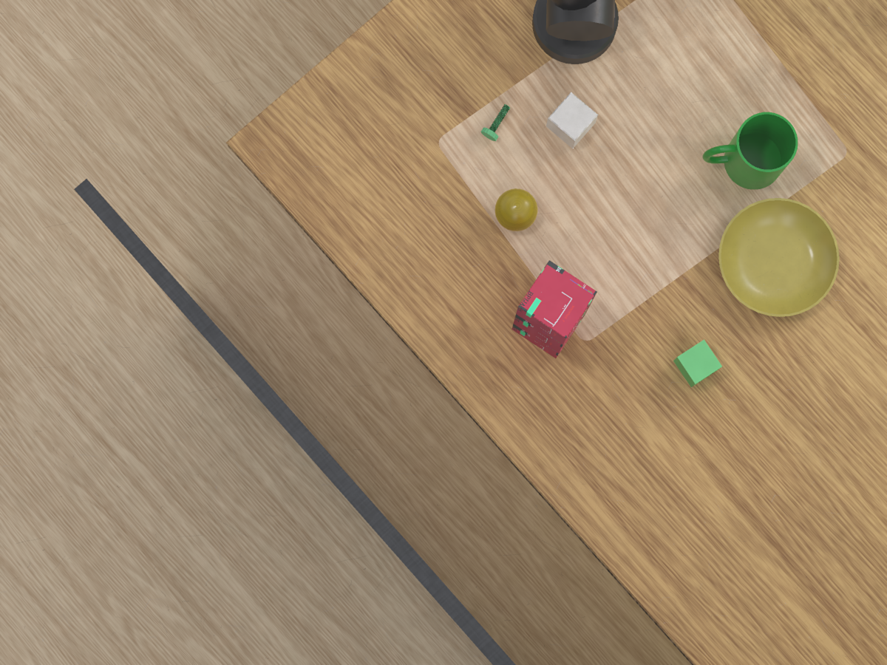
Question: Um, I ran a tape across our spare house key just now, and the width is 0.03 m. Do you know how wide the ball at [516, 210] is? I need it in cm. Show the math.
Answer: Depth ≈ 244.3 cm
Opposite edges: (501, 224), (531, 195)
Size in pixels = √((531 − 501)² + (224 − 195)²) = 42 px
Focal length ≈ 1860 px
Real size = depth × size in pixels / focal length = 244.3 × 42 / 1860 = 5.5 cm
